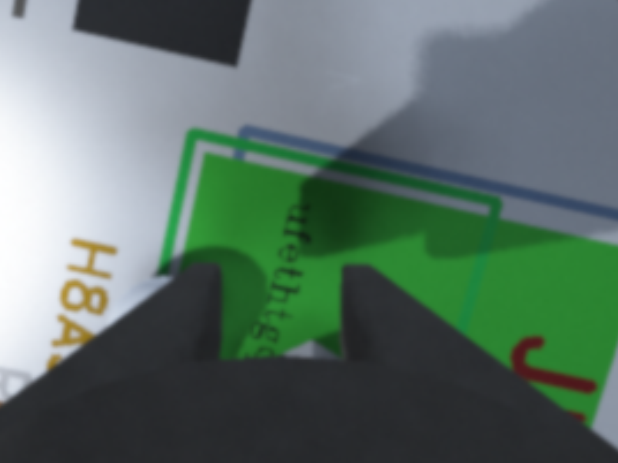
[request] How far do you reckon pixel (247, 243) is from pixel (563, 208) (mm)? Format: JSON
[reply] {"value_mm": 70}
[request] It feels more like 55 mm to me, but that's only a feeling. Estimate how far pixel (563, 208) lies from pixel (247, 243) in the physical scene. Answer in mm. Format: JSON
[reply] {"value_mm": 70}
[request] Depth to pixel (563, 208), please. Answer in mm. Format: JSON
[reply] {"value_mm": 194}
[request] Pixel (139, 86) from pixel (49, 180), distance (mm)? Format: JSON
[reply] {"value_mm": 29}
